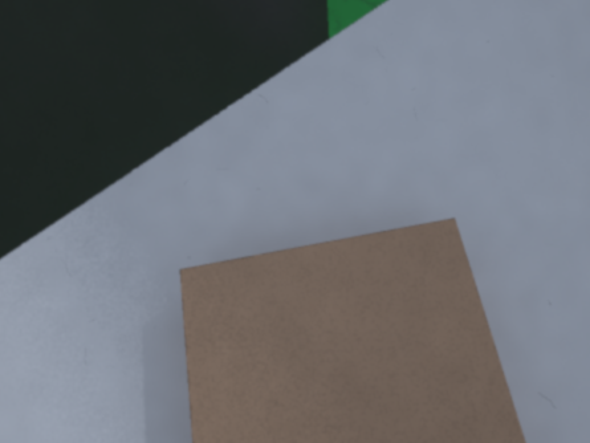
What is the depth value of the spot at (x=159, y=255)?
0.237 meters
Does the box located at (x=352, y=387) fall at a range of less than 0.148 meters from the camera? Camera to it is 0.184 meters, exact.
no
